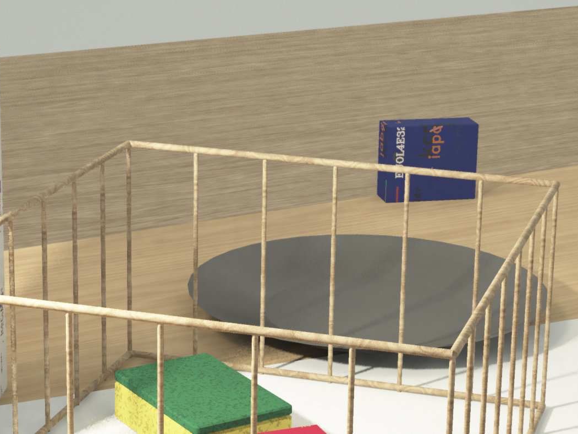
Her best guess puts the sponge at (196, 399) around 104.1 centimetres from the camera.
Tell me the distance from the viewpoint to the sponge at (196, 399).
107.5 centimetres
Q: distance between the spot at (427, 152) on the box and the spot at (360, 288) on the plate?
27.9 centimetres
